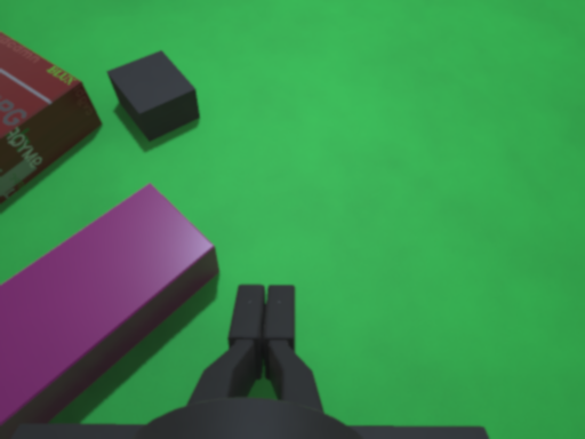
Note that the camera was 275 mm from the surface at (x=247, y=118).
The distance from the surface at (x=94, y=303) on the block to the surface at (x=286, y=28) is 273 mm.
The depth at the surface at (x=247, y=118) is 275 mm.
